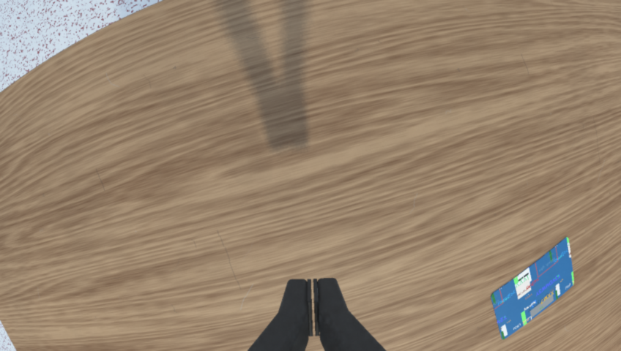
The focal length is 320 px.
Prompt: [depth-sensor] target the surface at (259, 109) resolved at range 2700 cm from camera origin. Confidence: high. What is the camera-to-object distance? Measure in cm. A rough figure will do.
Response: About 18 cm, going by the photo. Is 2700 cm a typo?

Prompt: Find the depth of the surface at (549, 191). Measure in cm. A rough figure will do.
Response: 19 cm

